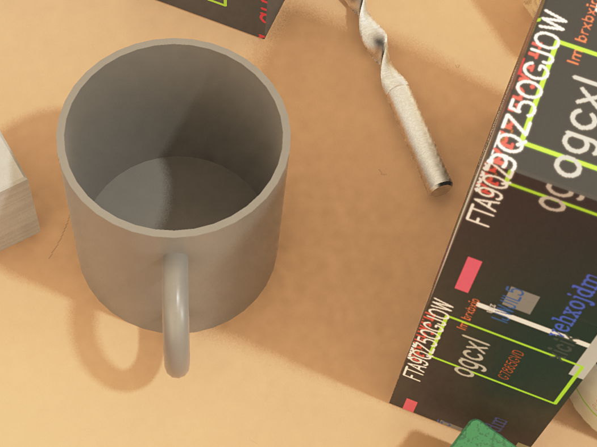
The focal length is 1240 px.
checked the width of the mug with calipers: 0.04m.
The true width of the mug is 0.04m.
